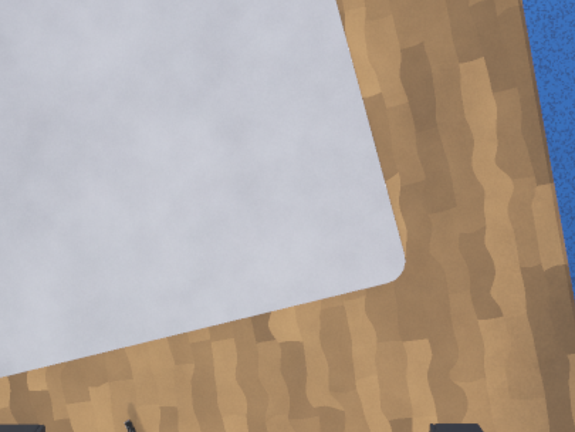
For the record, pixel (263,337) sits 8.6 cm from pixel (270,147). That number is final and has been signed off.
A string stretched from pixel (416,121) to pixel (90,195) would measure 15.6 cm.
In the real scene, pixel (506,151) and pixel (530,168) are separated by 1.2 cm, point to point.
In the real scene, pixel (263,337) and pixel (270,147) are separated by 8.6 cm, point to point.
